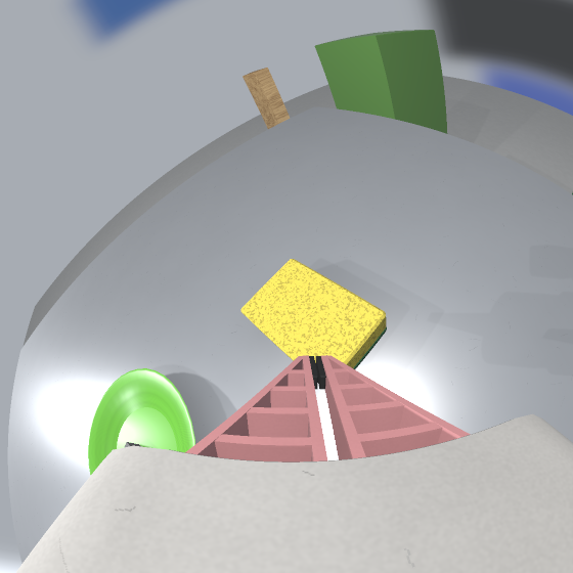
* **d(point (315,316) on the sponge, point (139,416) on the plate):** 22 cm.
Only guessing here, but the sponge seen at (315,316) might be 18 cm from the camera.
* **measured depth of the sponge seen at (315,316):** 19 cm.
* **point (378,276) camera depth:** 23 cm.
